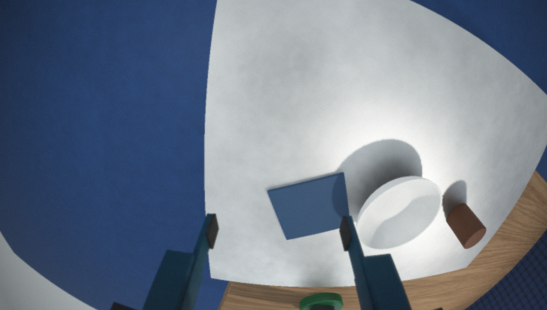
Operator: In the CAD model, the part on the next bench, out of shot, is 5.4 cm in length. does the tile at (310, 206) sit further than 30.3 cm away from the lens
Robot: no
